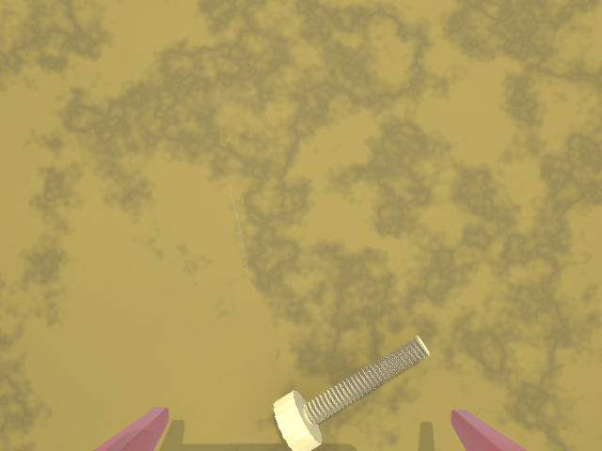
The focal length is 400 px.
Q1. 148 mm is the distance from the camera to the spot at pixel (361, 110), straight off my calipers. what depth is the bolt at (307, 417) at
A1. 135 mm

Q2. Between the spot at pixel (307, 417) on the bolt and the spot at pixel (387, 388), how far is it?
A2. 33 mm

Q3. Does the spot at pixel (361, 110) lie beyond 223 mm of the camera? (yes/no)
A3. No

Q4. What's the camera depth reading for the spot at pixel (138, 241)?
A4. 149 mm

